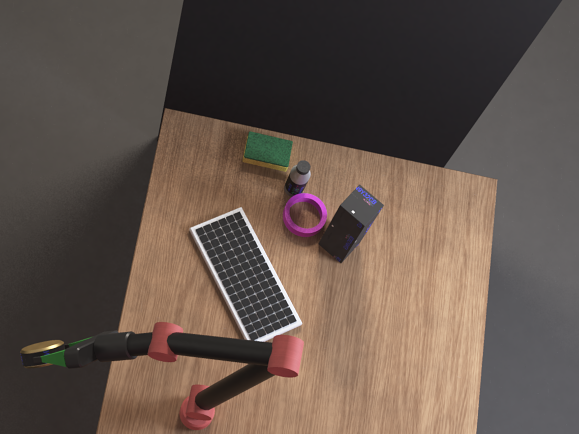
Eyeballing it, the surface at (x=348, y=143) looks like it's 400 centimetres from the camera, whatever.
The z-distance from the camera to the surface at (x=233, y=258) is 271 centimetres.
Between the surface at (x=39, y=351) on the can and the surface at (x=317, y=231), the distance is 73 centimetres.
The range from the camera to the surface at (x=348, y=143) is 350 centimetres.
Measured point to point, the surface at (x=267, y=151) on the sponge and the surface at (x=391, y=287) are 42 centimetres apart.
